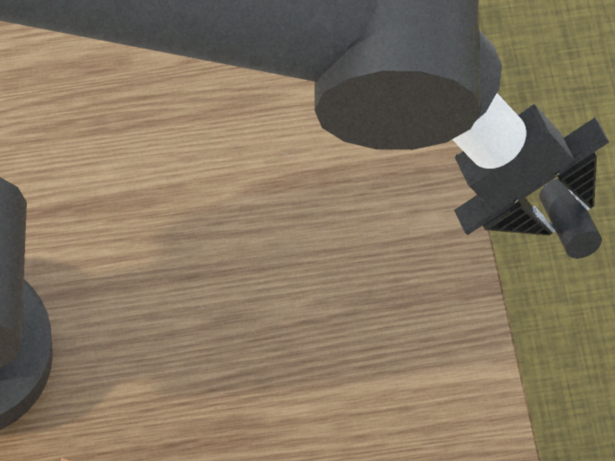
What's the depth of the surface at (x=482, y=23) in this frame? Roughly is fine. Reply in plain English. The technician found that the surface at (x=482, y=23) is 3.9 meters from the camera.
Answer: Seen from the camera, the surface at (x=482, y=23) lies at a depth of 3.9 meters.
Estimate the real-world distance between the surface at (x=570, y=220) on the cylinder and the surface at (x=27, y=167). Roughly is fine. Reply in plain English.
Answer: Taking depth into account, the surface at (x=570, y=220) on the cylinder and the surface at (x=27, y=167) are 0.5 meters apart.
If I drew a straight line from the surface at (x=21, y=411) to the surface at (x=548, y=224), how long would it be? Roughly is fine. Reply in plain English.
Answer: As the crow flies, the surface at (x=21, y=411) to the surface at (x=548, y=224) is 0.4 meters.
